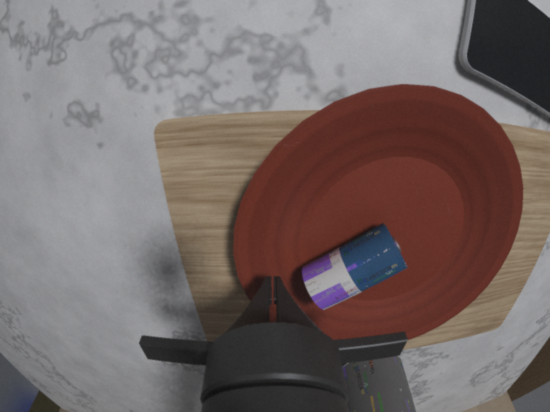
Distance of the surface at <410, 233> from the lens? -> 18.5 cm
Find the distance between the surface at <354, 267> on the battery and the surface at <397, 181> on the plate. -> 6 cm
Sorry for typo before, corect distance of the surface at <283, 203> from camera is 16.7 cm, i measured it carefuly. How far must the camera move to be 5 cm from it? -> 11.7 cm
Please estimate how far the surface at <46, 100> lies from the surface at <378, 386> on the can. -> 36.6 cm
